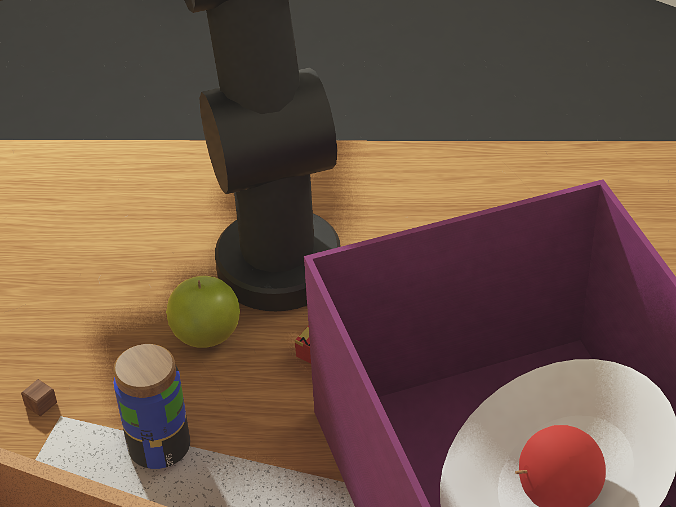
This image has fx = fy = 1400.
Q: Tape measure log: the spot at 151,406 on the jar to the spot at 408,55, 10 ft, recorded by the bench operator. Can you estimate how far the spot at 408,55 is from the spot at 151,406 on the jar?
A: 10 ft.
